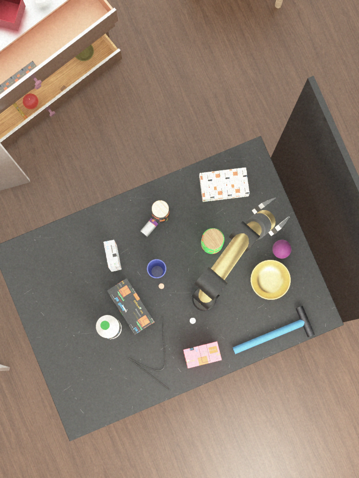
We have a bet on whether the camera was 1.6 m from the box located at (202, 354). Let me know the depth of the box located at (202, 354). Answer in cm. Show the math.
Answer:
Real size ≈ 6.2 cm
Edges: (200, 346), (204, 363)
Size in the image = √((204 − 200)² + (363 − 346)²) = 17 px
Focal length ≈ 1020 px
Distance from the camera = focal length × real size ÷ size in the image = 1020 × 6.2 ÷ 17 = 372.0 cm
